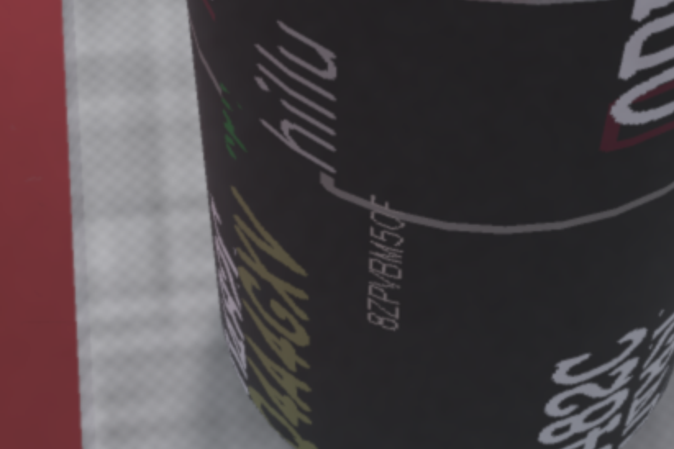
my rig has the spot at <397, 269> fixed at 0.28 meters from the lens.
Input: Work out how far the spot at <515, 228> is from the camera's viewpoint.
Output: 0.265 meters
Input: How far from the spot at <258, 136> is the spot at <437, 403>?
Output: 0.067 meters
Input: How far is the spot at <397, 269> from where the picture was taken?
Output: 0.28 meters
